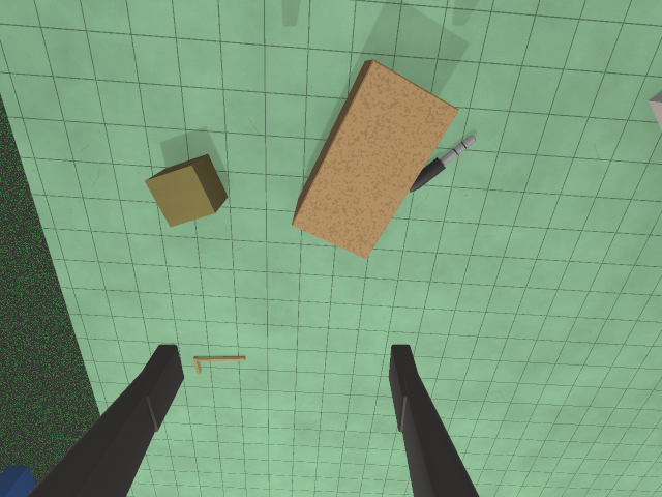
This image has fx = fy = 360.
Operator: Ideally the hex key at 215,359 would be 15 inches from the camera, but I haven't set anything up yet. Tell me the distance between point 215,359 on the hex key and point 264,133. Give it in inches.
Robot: 9.5 inches
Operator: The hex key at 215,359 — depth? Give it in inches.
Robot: 15.1 inches
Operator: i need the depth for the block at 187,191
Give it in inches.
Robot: 10.5 inches
